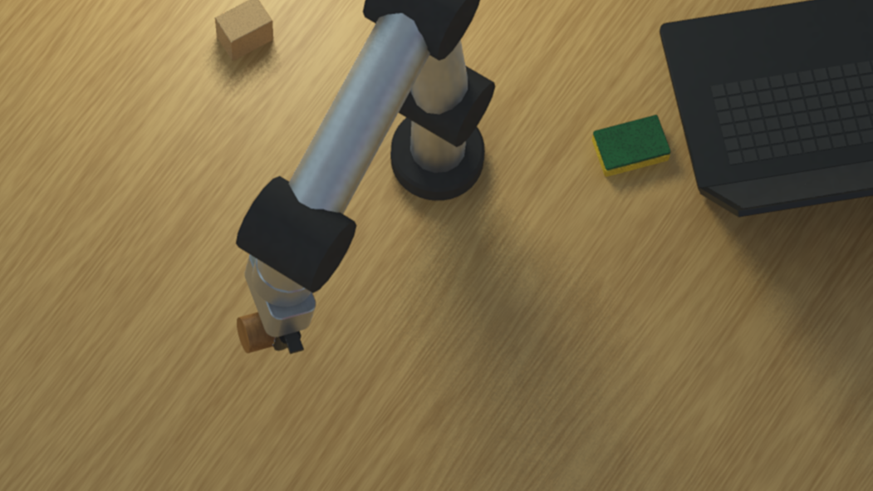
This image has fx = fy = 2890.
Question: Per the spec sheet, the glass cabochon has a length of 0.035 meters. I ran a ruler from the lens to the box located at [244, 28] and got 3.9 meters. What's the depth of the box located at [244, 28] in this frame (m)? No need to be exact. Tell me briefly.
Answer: The camera sees the box located at [244, 28] at a depth of 3.9 meters.

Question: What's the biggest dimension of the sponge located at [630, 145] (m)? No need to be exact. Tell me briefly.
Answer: The longest visible dimension of the sponge located at [630, 145] is 0.1 meters.

